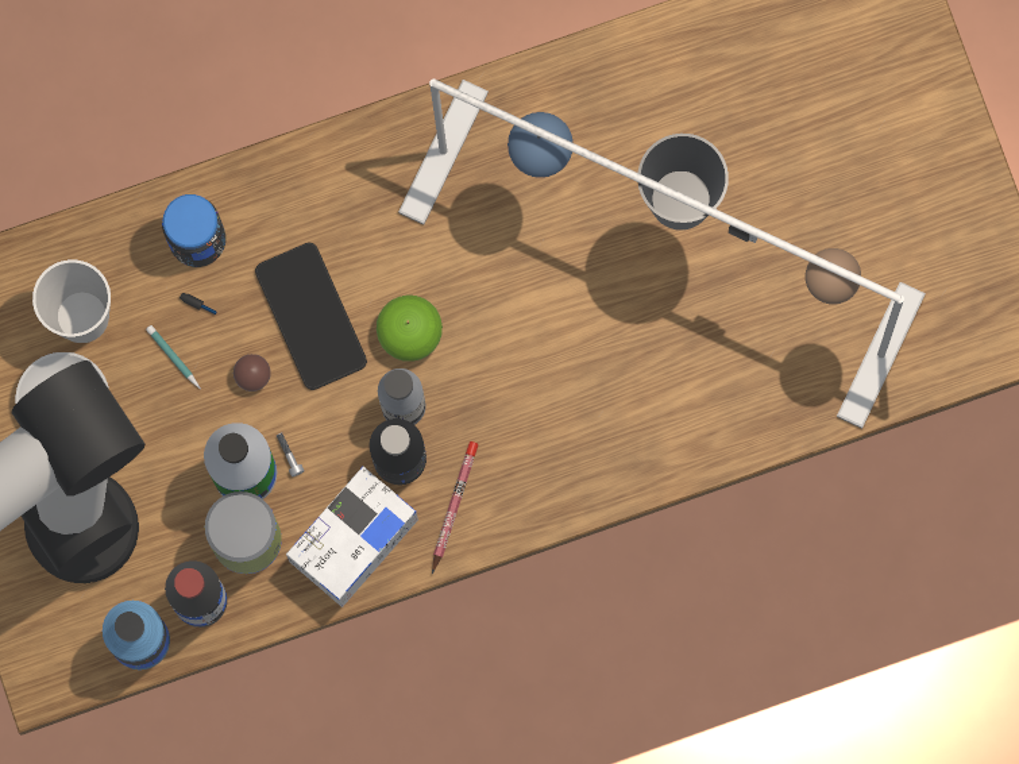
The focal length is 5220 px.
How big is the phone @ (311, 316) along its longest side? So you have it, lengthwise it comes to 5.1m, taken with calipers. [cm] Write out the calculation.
5.1m can't be right, so I'll go by the picture.
Depth ≈ 556.7 cm
Edge pixels: (283, 252), (338, 378)
Apparent size = √((338 - 283)² + (378 - 252)²) = 137 px
Physical size = depth × apparent size / focal length = 556.7 × 137 / 5220 = 14.6 cm
